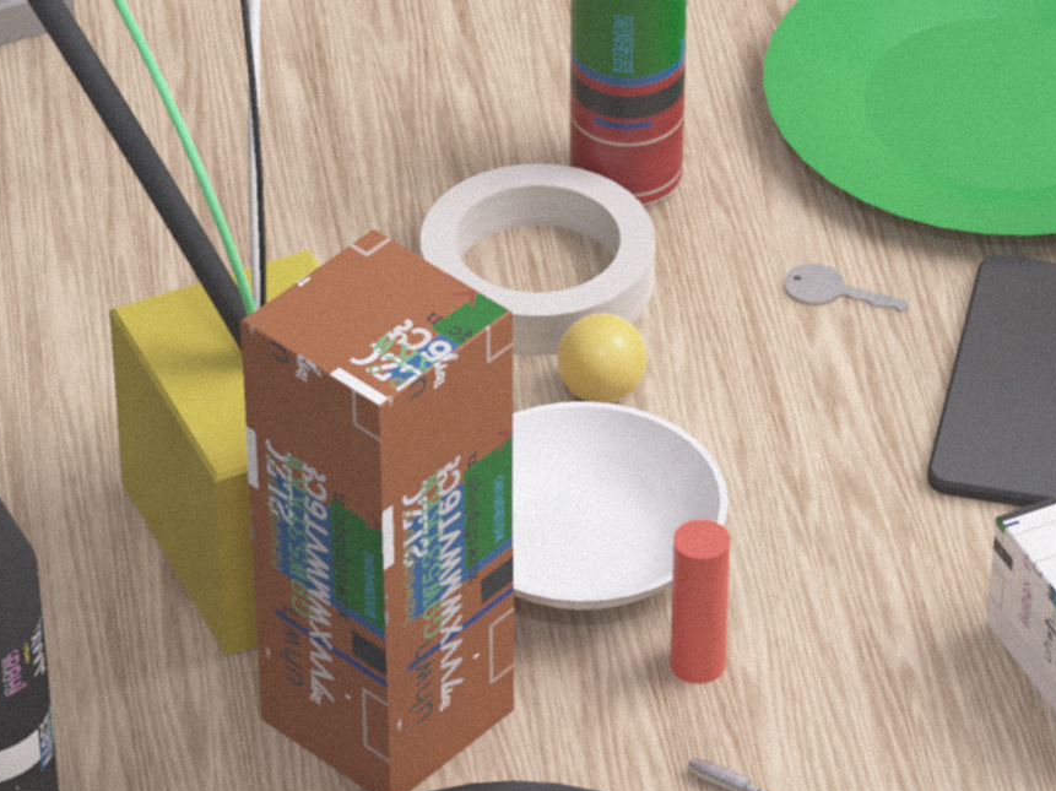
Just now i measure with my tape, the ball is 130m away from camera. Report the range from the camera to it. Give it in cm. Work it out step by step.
130m can't be right, so I'll go by the picture.
Real size ~ 3.9 cm
Endpoints: (557, 358), (645, 358)
Size in pixels = 645 - 557 = 88 px
Focal length ~ 5000 px
Distance = focal length * real size / size in pixels = 5000 * 3.9 / 88 = 221.6 cm
